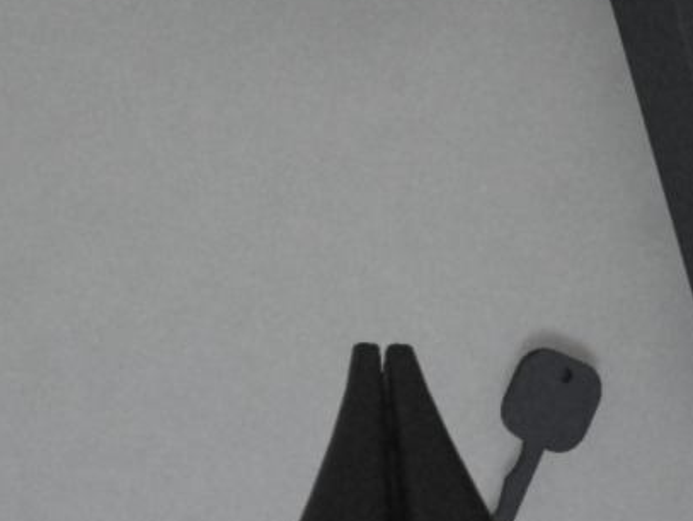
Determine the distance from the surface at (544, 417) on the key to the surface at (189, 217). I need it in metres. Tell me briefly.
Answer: ~0.108 meters
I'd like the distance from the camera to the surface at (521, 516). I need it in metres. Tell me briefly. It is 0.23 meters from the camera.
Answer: 0.23 meters from the camera.
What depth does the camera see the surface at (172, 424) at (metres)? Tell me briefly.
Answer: Depth: 0.2 meters.
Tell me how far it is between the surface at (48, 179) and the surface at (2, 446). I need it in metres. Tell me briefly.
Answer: Straight line: 0.062 meters.
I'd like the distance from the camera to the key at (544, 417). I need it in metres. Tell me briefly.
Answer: That's 0.224 meters.
